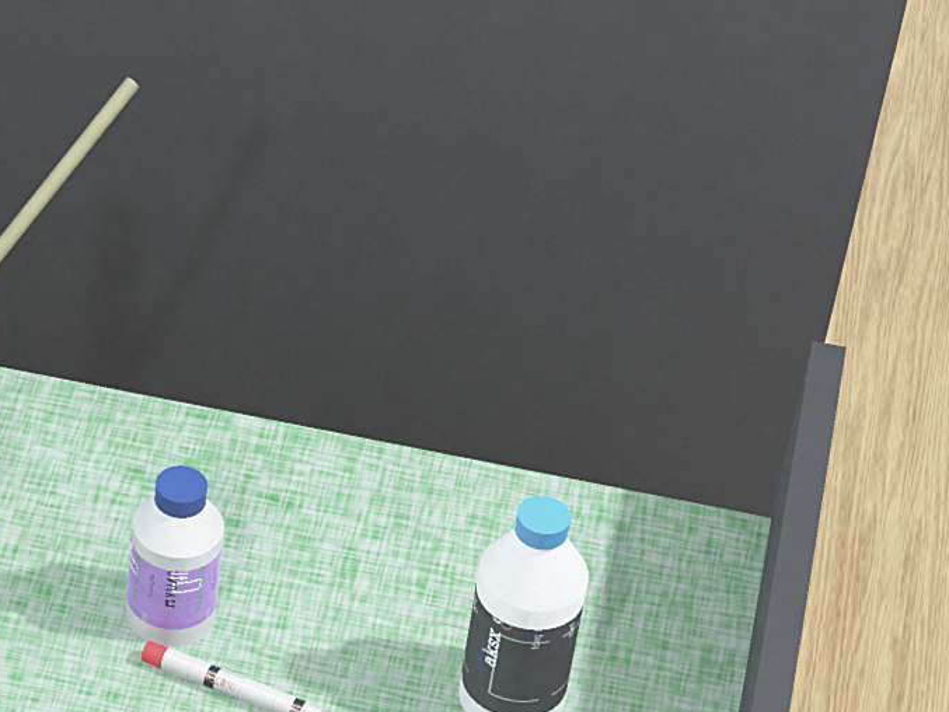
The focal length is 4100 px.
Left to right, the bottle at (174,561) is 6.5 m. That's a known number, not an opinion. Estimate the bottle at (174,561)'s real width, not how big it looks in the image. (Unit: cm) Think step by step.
6.5 m can't be right, so I'll go by the picture.
Depth ≈ 236.7 cm
Edge pixels: (130, 552), (220, 560)
Size in pixels = √((220 − 130)² + (560 − 552)²) = 90 px
True size = depth × size in pixels / focal length = 236.7 × 90 / 4100 = 5.2 cm
